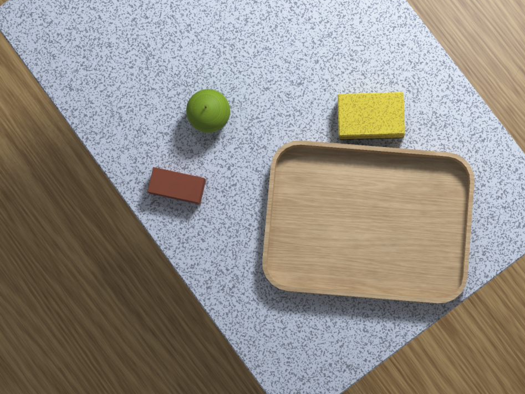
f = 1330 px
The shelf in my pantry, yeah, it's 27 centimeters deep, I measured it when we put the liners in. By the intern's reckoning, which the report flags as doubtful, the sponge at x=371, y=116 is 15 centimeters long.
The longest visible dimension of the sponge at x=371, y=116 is 10 centimeters.
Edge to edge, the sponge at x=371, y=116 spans 7 centimeters.
